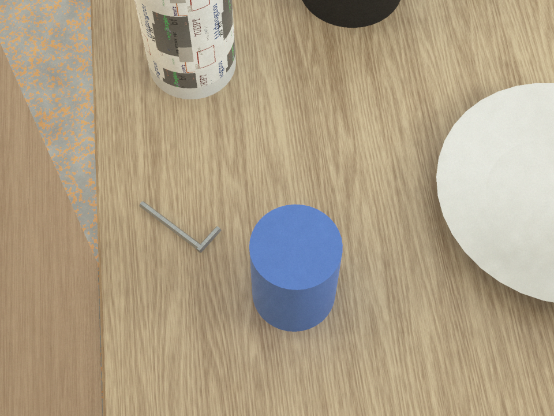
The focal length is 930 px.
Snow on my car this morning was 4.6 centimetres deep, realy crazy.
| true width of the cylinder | 5.3 centimetres. |
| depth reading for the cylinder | 55.4 centimetres. |
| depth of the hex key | 64.3 centimetres. |
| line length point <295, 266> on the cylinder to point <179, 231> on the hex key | 12 centimetres. |
